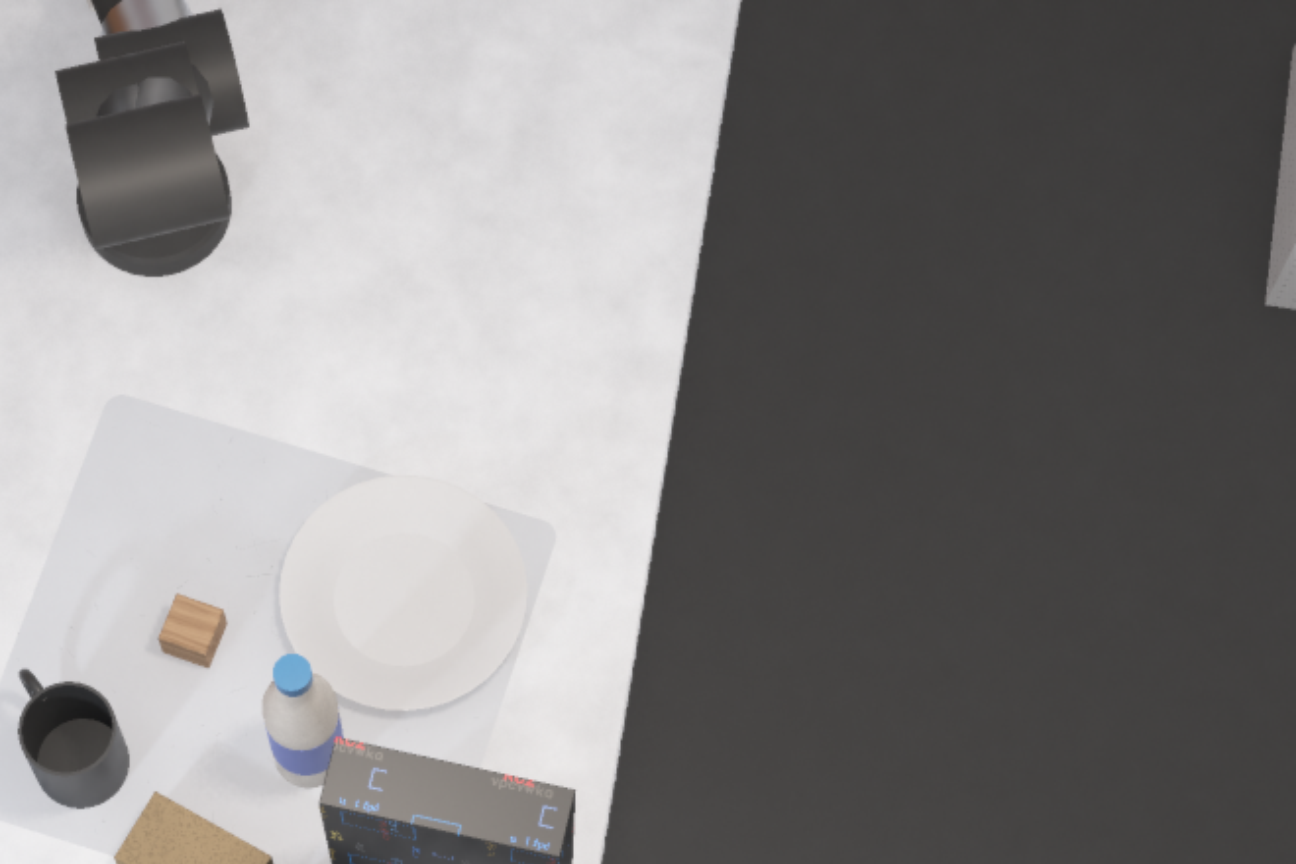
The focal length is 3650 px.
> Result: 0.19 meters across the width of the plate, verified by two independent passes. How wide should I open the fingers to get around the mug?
0.07 meters
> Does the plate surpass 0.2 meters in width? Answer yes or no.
No.
